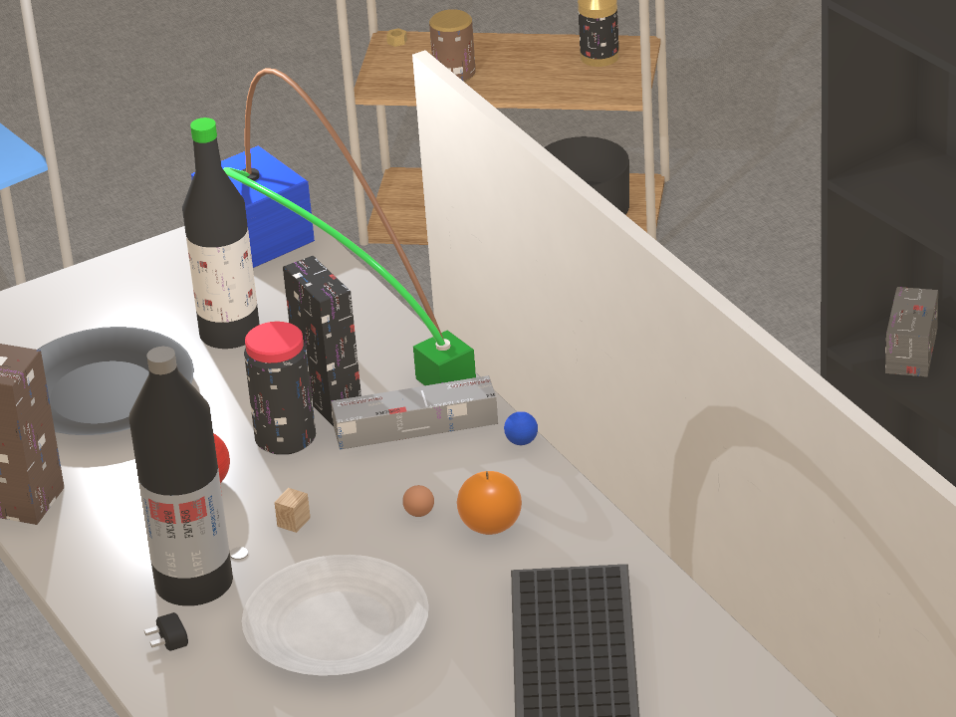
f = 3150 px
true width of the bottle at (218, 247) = 0.07 meters.
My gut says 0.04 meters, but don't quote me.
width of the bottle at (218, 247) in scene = 0.07 meters.
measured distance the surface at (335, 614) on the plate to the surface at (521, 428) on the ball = 0.36 meters.
